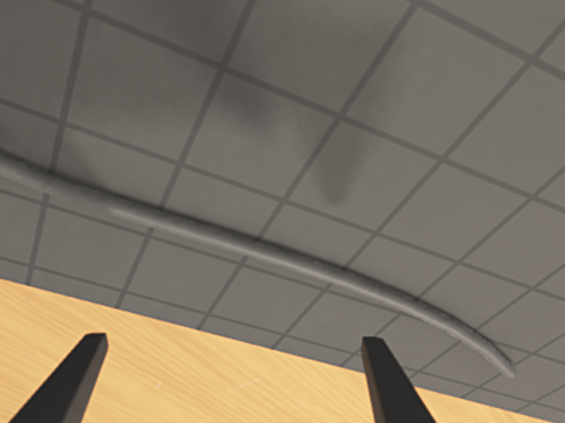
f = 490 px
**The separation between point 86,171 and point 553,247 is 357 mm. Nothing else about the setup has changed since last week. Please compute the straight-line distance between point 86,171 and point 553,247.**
357 mm.

